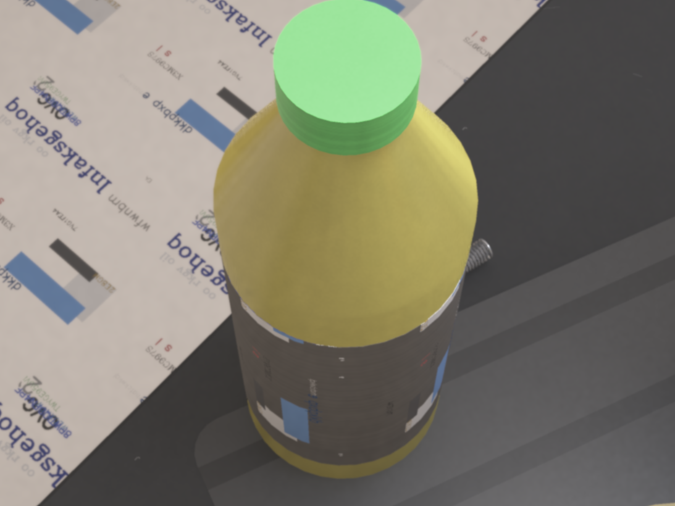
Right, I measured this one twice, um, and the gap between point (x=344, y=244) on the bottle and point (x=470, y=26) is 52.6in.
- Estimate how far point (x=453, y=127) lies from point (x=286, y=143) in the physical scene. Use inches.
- about 8.5in
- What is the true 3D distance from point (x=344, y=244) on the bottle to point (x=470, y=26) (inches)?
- 52.6in
